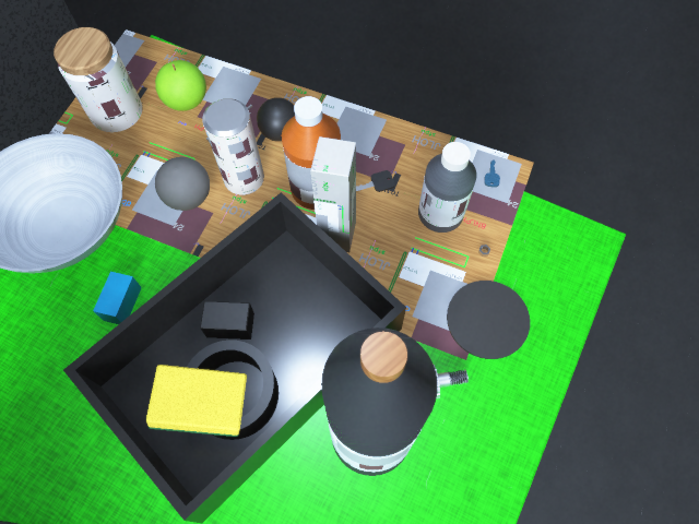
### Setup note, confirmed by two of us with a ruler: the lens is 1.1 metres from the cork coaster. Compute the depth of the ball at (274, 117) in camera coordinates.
0.796 metres

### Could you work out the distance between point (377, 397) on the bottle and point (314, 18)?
1.699 metres

